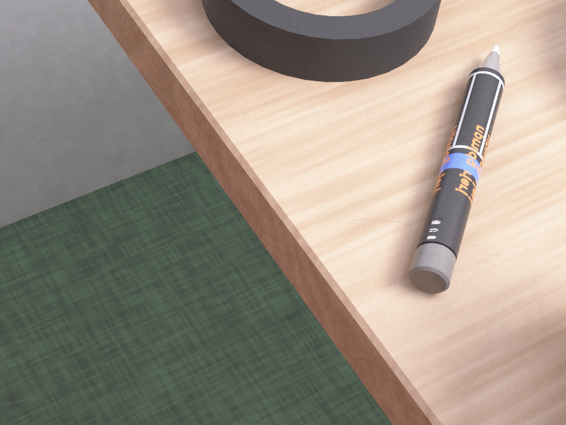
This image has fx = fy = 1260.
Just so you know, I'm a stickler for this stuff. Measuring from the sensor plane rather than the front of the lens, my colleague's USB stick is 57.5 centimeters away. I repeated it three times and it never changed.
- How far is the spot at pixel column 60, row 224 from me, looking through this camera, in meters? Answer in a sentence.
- Measured from the camera, the spot at pixel column 60, row 224 is 1.208 m away.
